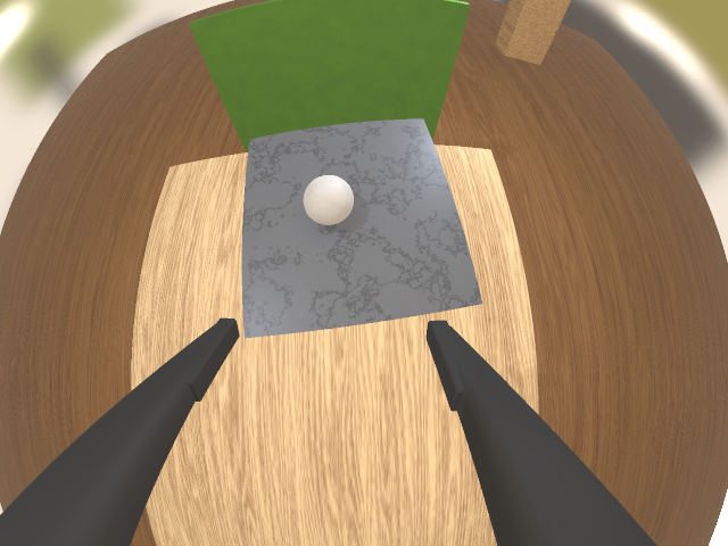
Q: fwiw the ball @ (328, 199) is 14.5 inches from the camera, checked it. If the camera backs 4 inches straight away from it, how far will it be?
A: 18.5 inches.
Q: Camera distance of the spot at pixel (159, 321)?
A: 15 inches.
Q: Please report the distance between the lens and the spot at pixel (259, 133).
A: 33.8 inches.
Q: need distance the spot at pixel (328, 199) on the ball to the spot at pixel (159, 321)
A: 13.5 inches.
